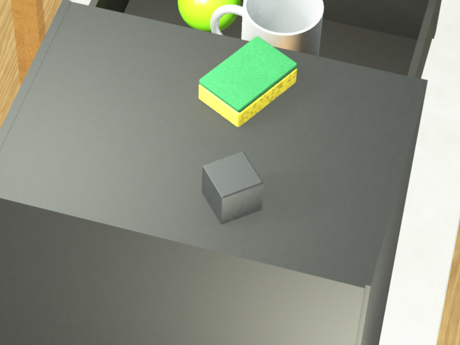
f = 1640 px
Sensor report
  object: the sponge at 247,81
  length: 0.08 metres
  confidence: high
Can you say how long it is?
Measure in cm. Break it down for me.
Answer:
Physical span = 8.0 cm (from the question)
So the length is 8.0 cm.
